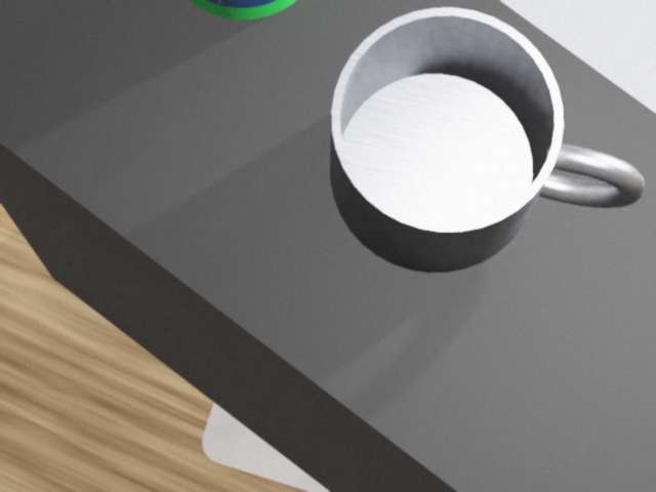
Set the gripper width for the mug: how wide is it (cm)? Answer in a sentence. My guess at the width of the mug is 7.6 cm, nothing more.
I'd estimate 9.6 cm.

